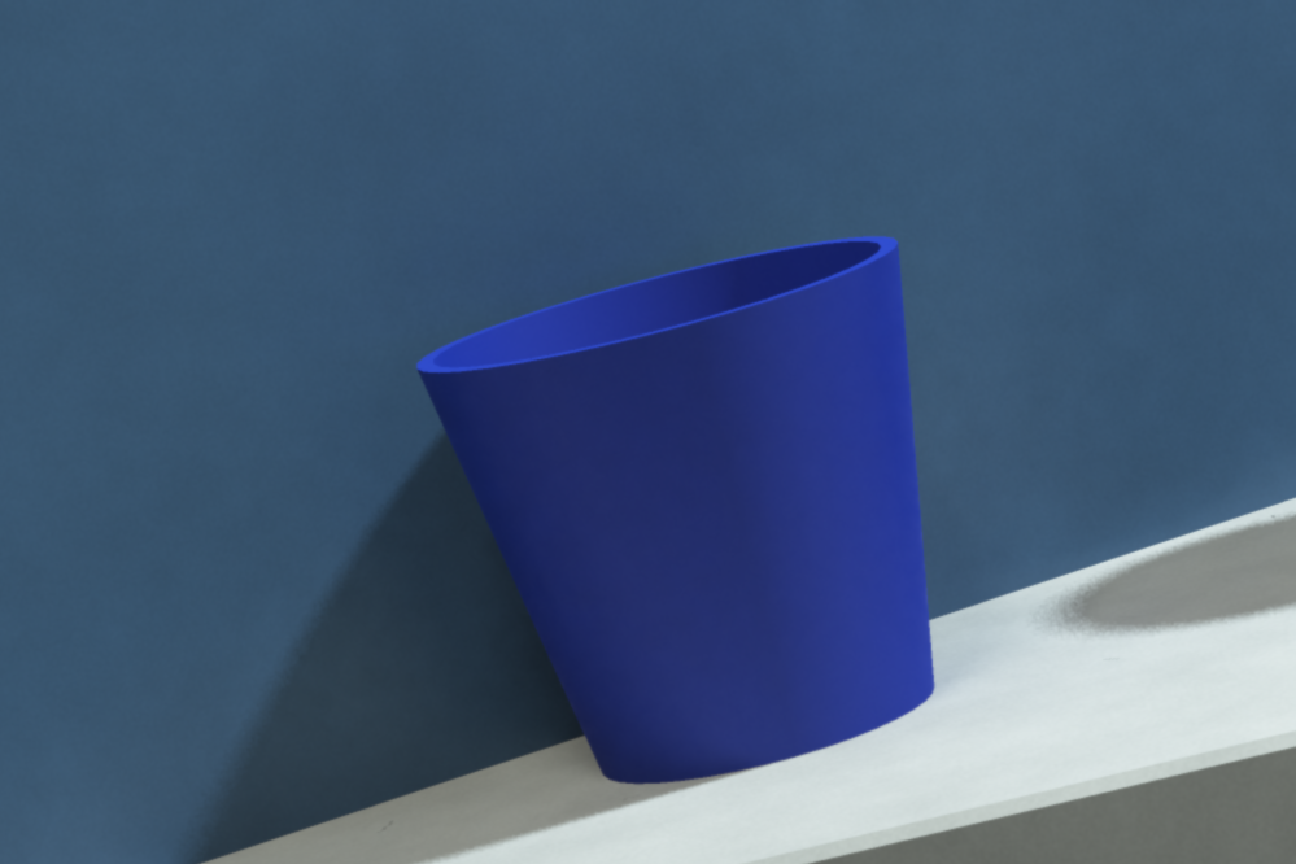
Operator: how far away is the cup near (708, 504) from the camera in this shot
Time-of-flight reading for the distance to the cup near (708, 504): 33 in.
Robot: 33 in
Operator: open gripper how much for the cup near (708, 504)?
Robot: 2.9 in
